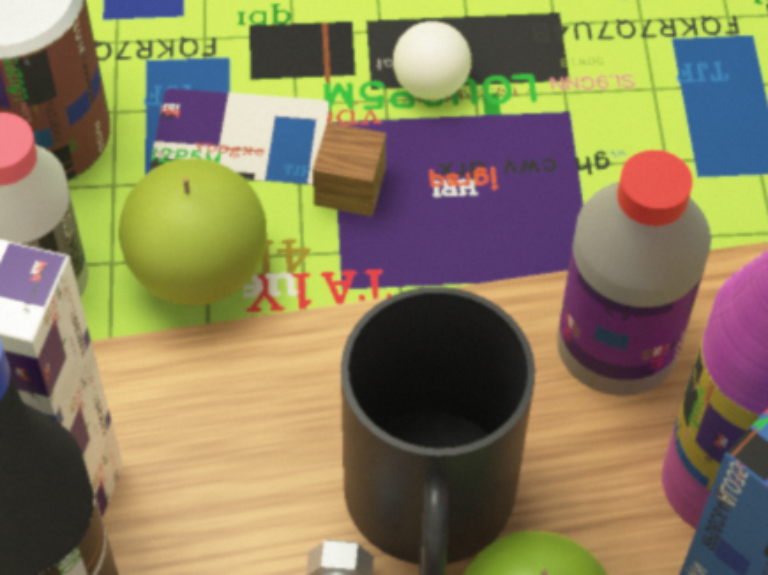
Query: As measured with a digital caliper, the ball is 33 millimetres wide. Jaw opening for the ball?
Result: 33 millimetres
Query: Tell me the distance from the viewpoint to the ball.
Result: 776 millimetres
